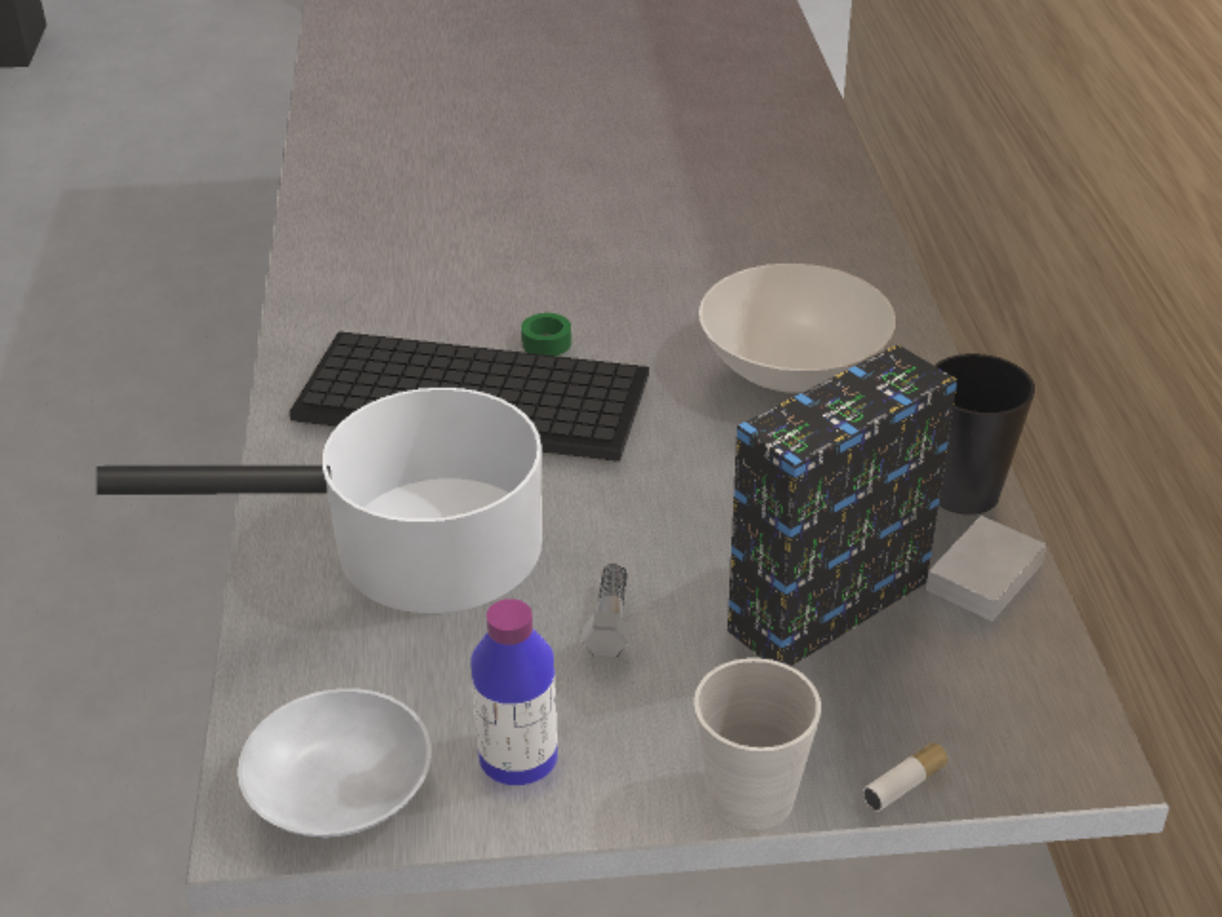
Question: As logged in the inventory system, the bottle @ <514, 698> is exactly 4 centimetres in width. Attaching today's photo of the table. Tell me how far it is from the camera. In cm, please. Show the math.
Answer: True size ≈ 4.0 cm (given)
Endpoints: (474, 693), (554, 689)
Size in pixels = √((554 − 474)² + (693 − 689)²) = 80 px
Focal length ≈ 1650 px
Distance from the camera = focal length × true size ÷ size in pixels = 1650 × 4.0 ÷ 80 = 82.5 cm
